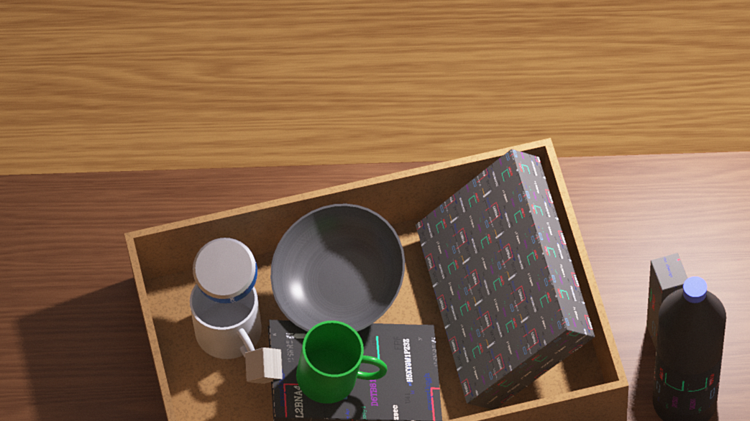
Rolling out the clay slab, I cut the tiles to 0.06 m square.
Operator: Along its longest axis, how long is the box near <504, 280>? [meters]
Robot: 0.3 m
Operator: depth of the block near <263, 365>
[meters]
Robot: 4.34 m
